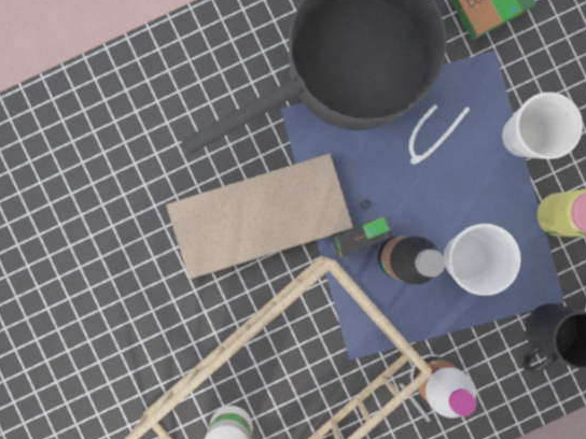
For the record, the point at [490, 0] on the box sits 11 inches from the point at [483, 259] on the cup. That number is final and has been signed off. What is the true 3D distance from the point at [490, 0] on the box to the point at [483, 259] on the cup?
11 inches.
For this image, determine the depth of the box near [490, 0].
33.9 inches.
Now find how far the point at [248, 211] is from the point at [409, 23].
10.7 inches.
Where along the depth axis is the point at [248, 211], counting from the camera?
33.2 inches.
